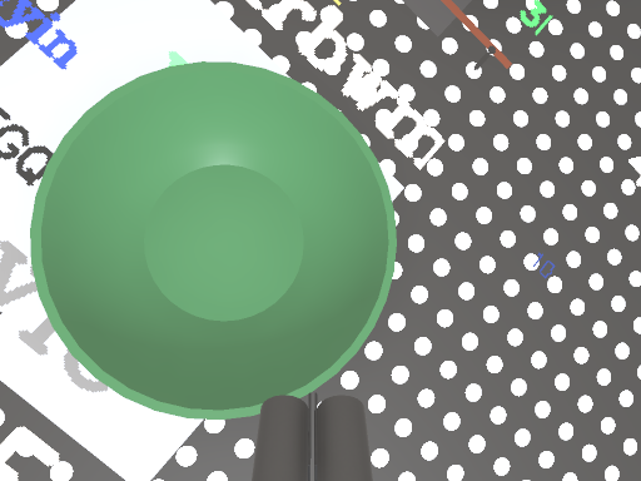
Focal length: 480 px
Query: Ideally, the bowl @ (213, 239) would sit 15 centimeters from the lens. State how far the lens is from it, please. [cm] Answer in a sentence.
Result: The distance from the camera to the bowl @ (213, 239) is 18.5 centimeters.
